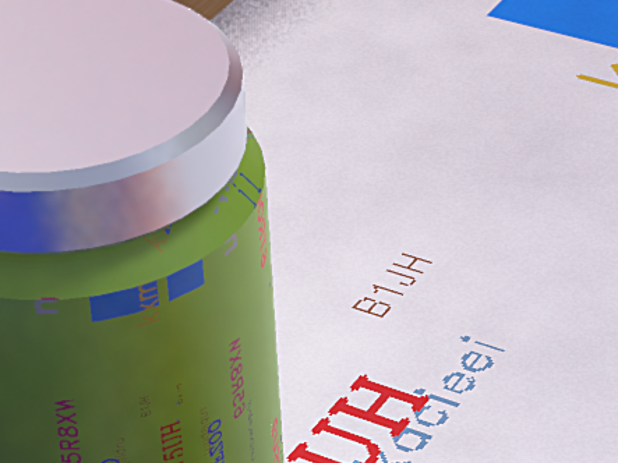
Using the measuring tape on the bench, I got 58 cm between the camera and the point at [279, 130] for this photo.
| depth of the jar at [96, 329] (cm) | 37 |
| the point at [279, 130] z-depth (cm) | 58 |
